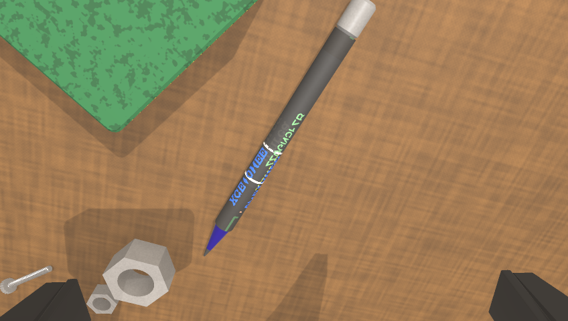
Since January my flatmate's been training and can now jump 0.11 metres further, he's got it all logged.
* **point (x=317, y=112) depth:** 0.15 metres
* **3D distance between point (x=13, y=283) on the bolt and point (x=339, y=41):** 0.19 metres
